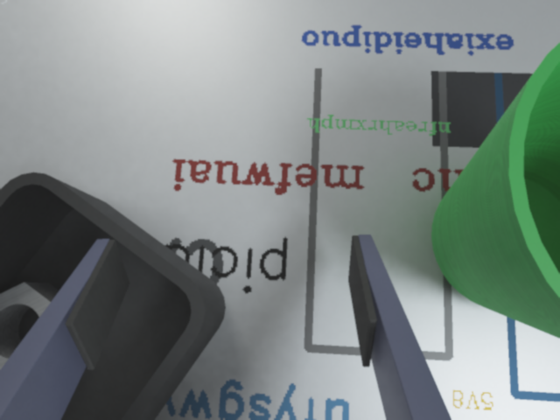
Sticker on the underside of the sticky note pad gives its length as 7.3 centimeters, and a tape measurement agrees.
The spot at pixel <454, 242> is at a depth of 14.1 centimeters.
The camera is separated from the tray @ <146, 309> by 17.8 centimeters.
